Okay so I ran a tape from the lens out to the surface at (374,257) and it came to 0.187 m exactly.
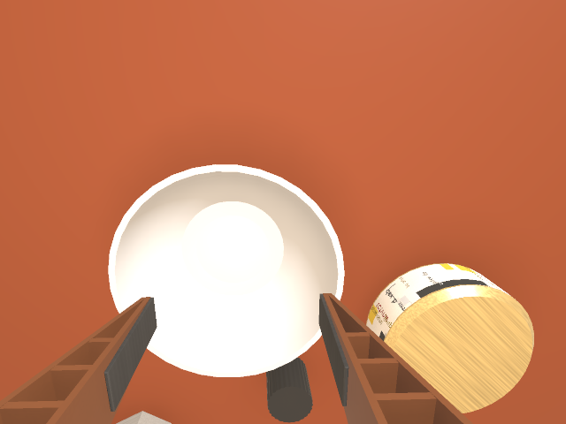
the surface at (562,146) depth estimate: 0.177 m
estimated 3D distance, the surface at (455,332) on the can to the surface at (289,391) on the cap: 0.089 m
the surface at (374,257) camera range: 0.187 m
